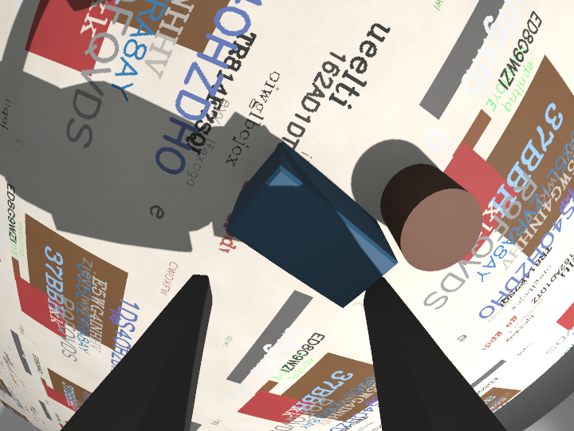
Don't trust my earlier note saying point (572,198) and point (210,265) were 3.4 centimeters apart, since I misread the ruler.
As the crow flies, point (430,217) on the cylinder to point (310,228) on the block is 4.6 centimeters.
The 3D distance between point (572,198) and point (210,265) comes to 22.7 centimeters.
